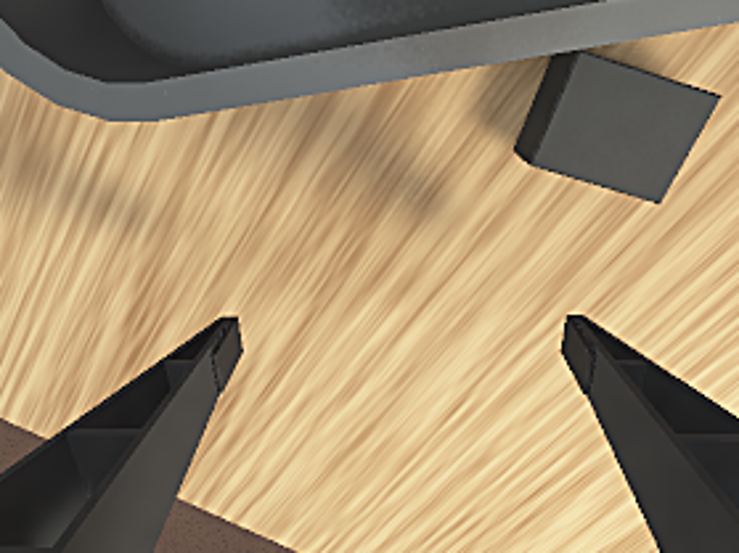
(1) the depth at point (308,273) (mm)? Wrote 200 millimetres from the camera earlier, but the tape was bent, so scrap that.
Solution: About 179 millimetres.
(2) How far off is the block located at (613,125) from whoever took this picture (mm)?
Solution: It's roughly 132 millimetres from the lens.
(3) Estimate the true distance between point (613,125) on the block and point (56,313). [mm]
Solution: 202 millimetres
